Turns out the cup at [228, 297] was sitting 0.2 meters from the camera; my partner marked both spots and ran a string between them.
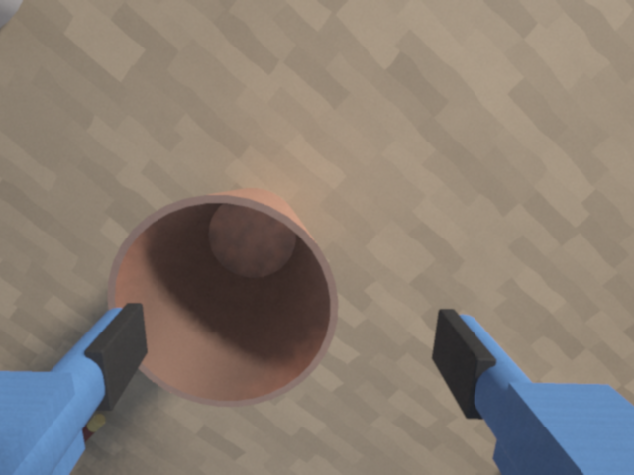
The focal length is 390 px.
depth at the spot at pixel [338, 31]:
0.196 meters.
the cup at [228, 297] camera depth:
0.2 meters.
